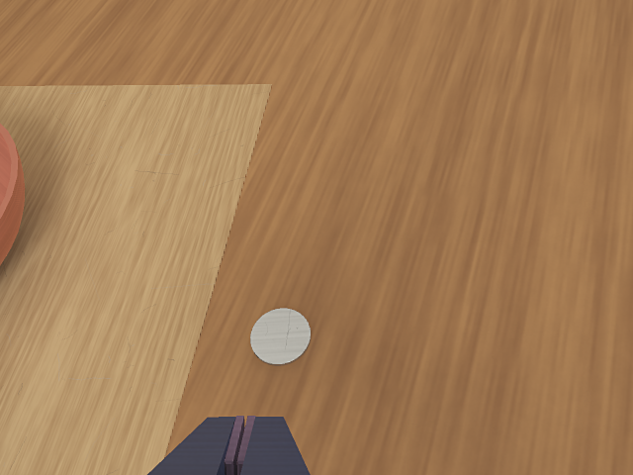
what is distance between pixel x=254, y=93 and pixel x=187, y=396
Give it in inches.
It's about 6.6 inches.
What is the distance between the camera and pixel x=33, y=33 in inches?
15.4 inches.
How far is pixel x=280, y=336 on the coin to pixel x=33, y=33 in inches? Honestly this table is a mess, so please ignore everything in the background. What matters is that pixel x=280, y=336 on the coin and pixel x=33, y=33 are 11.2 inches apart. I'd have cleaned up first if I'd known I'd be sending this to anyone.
Straight line: 11.2 inches.
